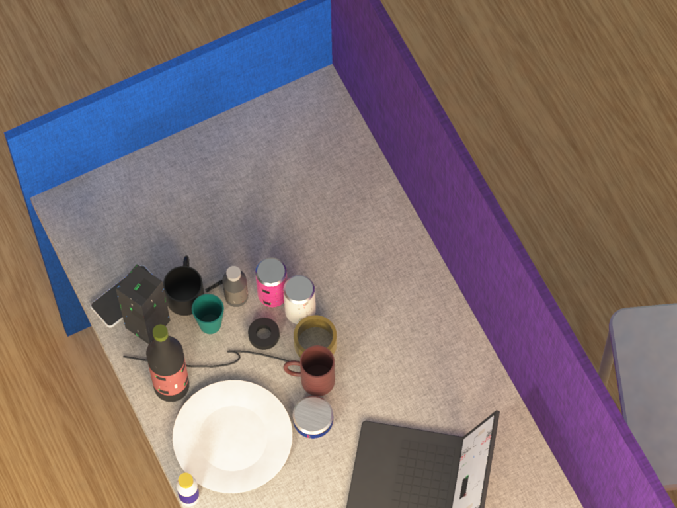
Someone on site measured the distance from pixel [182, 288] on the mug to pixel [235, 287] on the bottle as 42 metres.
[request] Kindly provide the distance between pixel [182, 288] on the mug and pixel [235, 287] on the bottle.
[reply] Roughly 0.16 metres. The 42 metres figure must have the wrong number or unit.
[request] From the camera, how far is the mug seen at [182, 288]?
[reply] roughly 5.07 metres
